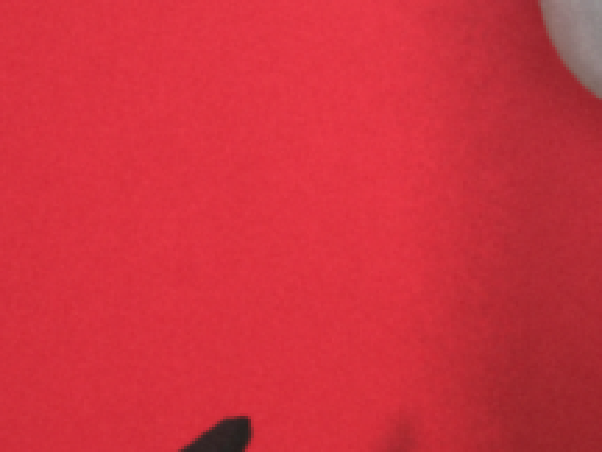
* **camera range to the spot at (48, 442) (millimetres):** 346
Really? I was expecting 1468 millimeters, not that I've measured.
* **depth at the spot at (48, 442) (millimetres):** 346
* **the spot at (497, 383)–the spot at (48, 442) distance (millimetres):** 175
